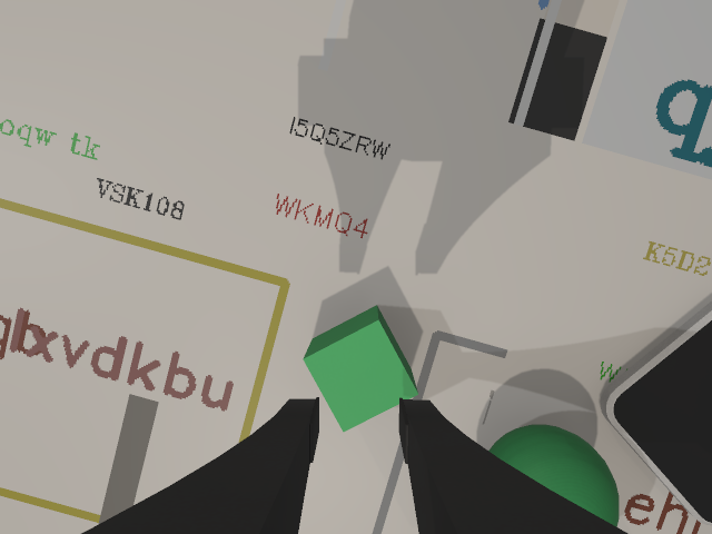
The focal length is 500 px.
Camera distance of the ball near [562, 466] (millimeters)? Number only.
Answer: 162
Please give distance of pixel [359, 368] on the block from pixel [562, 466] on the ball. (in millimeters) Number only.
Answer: 72
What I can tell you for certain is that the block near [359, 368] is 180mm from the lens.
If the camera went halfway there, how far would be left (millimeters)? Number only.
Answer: 90
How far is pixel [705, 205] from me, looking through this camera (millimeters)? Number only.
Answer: 202
